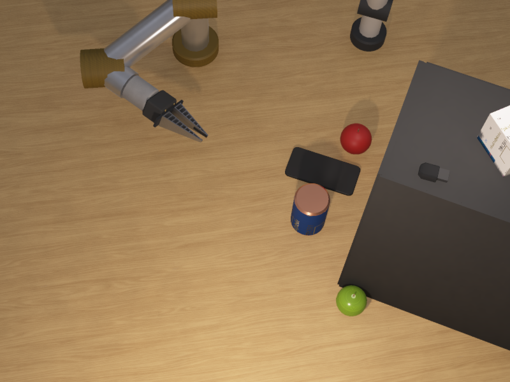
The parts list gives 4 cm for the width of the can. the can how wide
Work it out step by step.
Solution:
Actual span = 4.0 cm (from the question)
So the width is 4.0 cm.
